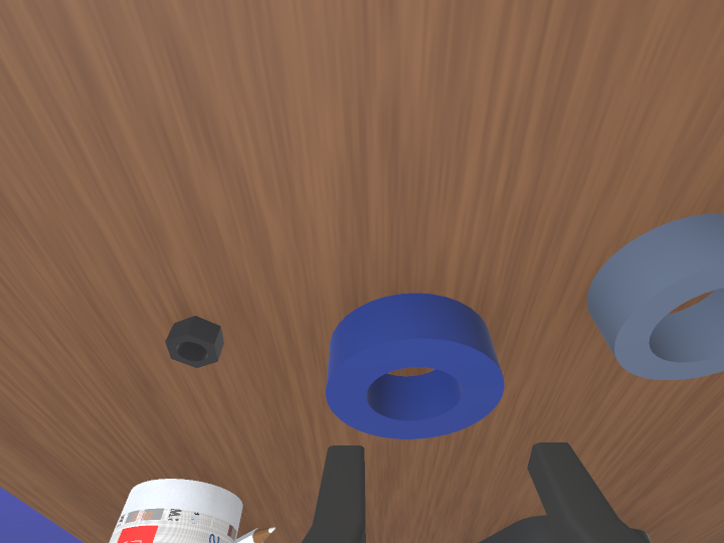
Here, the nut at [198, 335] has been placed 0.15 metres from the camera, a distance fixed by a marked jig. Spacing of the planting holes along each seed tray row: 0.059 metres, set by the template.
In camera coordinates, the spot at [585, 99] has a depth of 0.1 metres.
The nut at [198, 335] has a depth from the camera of 0.15 metres.
